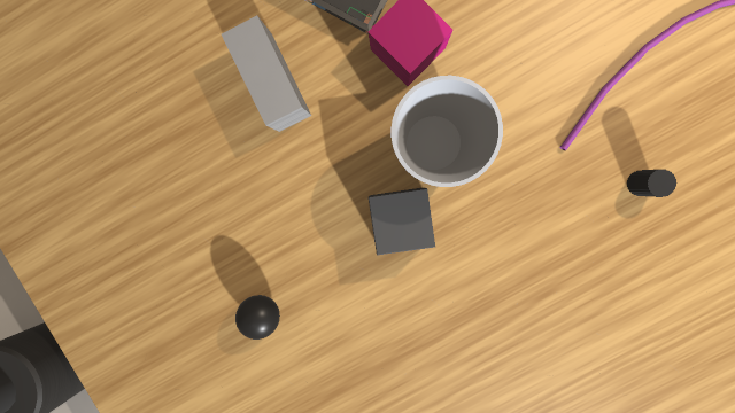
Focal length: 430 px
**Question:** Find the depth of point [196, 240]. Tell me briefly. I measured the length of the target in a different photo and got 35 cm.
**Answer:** Relative to the camera, point [196, 240] sits at a depth of 41.4 cm.

